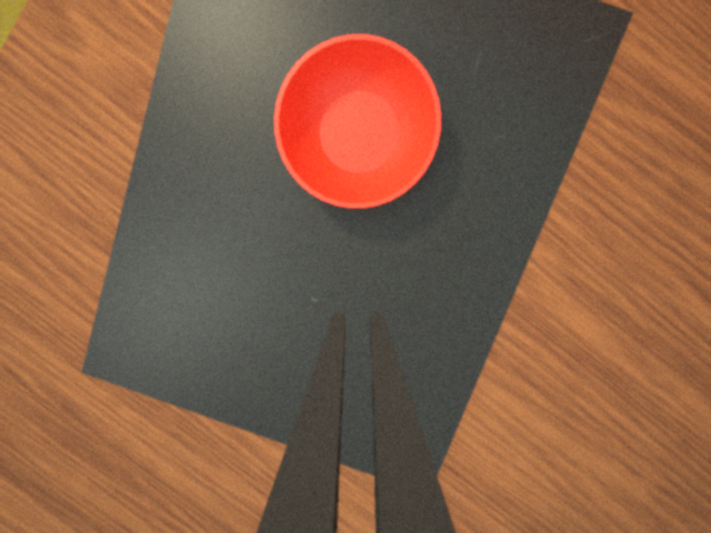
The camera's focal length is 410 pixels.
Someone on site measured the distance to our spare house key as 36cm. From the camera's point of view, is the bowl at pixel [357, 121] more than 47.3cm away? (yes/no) no
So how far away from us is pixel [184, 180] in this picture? ~33cm
